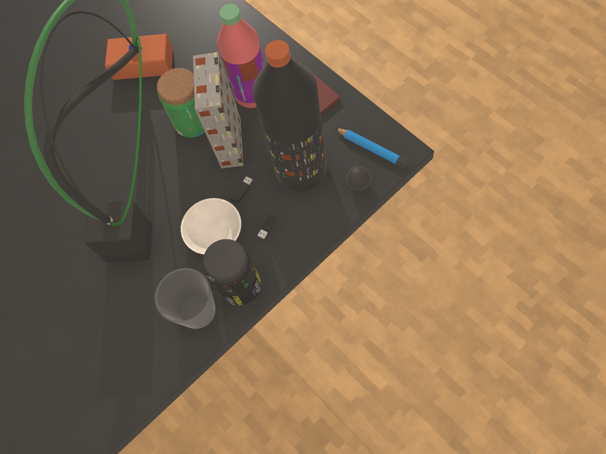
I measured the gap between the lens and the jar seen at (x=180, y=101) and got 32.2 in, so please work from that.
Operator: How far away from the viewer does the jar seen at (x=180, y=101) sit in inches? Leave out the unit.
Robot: 32.2
